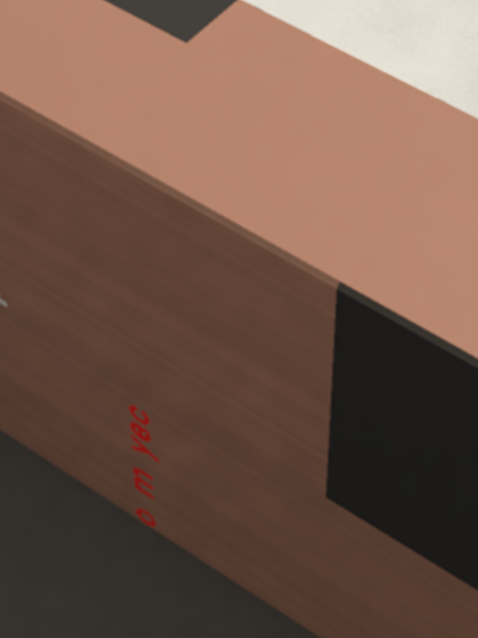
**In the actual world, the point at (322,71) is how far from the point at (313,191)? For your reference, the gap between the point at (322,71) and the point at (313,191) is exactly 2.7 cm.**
2.7 cm.

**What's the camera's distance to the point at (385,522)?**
About 32.5 cm.

